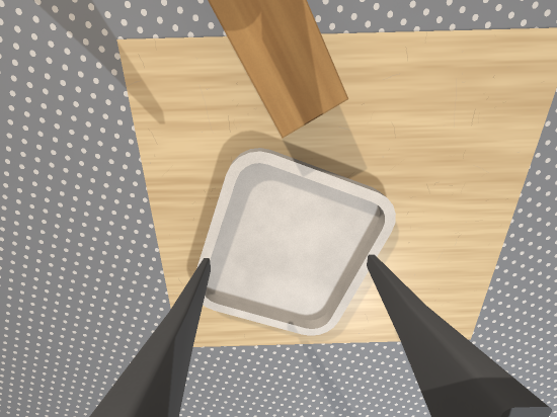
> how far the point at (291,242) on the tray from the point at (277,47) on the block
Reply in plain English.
About 5 inches, straight-line.
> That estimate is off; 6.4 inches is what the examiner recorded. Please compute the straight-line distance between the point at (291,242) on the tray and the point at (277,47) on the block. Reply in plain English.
6.4 inches
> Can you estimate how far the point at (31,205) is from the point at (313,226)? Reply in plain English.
I get 10.2 inches.
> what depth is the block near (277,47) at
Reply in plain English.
7.3 inches.
